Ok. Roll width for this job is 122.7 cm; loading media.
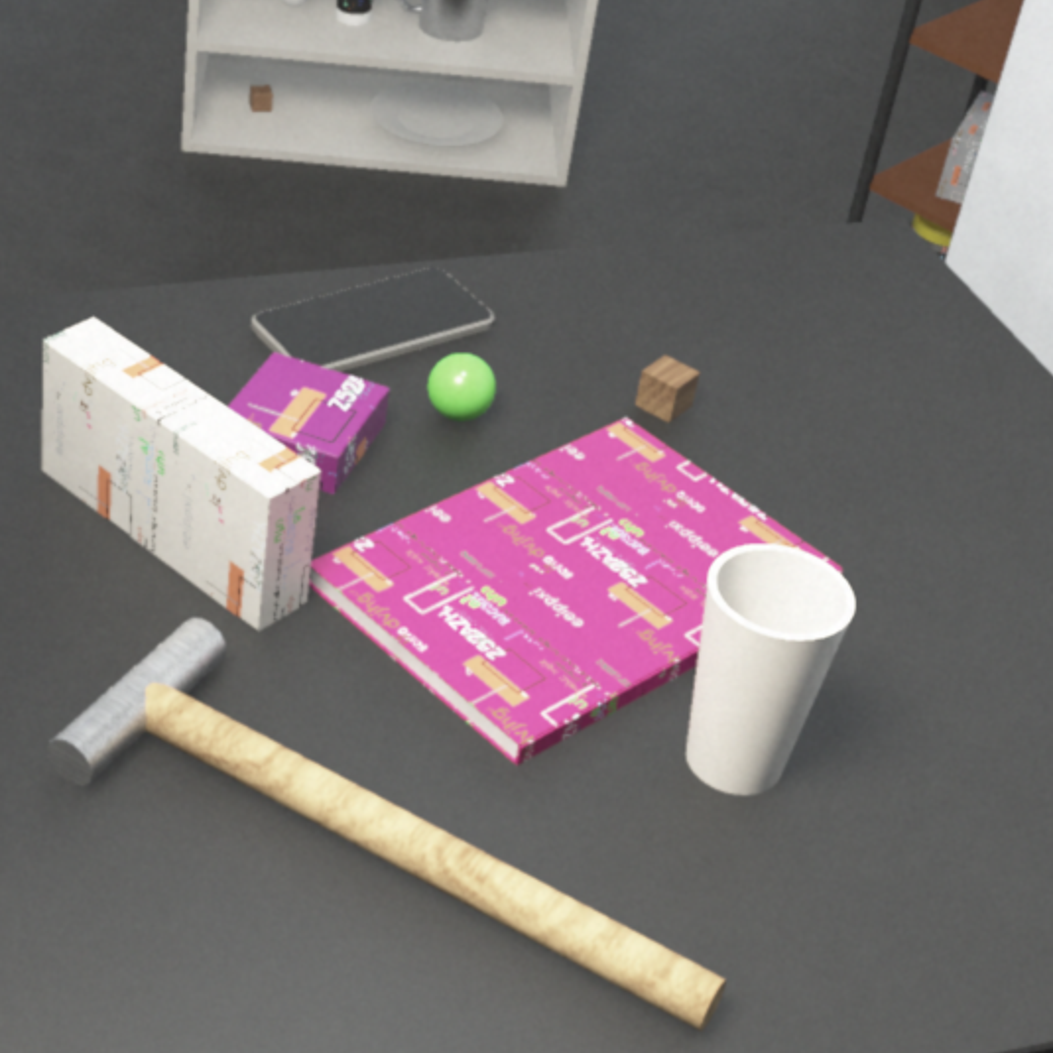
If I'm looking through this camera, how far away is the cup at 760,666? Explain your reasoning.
Real size ≈ 12.0 cm
Edge pixels: (699, 776), (799, 551)
Size in the image = sqrt((799 - 699)^2 + (776 - 551)^2) = 246 px
Focal length ≈ 2160 px
Distance = focal length * real size / size in the image = 2160 * 12.0 / 246 = 105.4 cm
